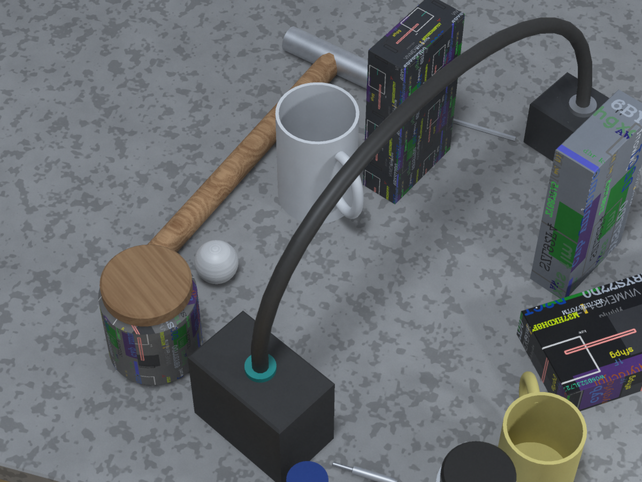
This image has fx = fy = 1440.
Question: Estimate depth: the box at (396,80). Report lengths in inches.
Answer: 49.1

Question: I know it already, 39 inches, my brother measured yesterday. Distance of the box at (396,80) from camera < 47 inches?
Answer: Yes.

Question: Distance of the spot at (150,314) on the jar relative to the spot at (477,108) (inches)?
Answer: 14.1

